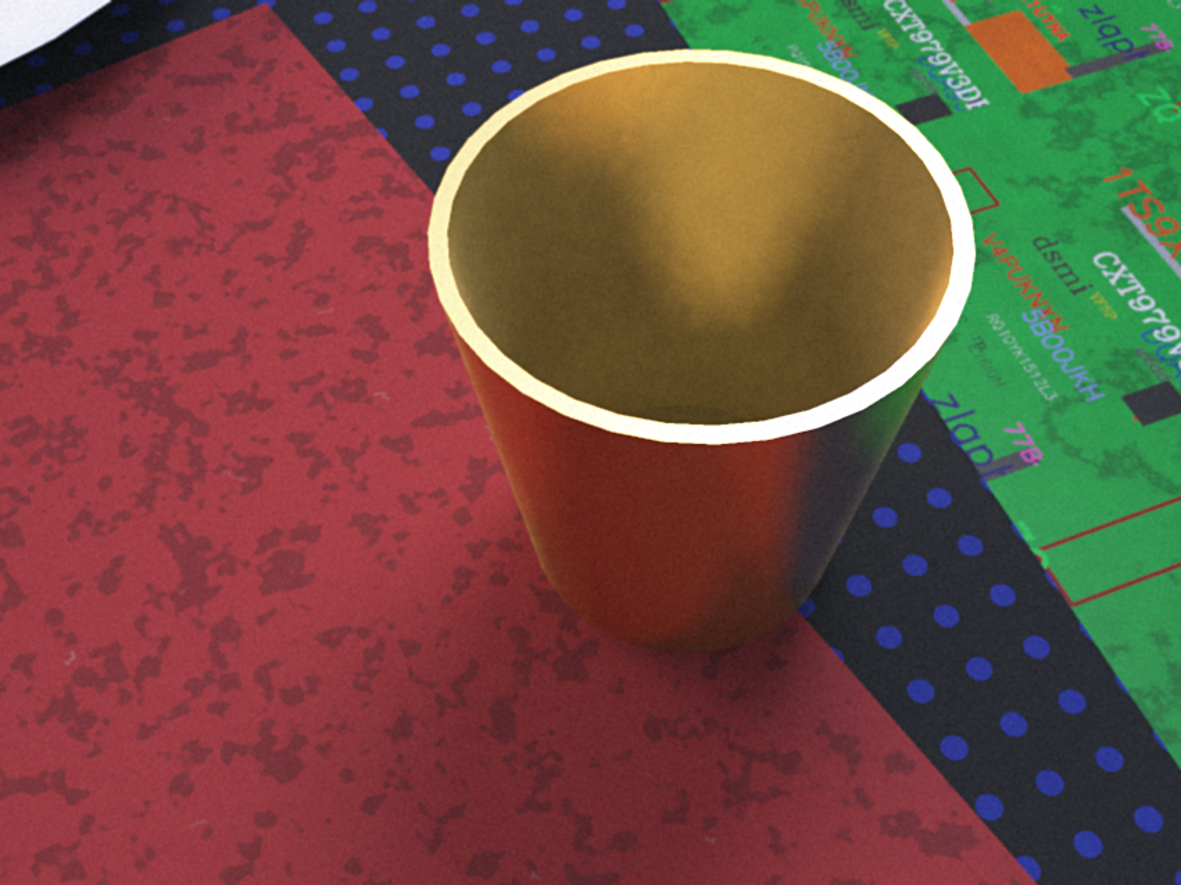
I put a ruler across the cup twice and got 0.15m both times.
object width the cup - 0.15m
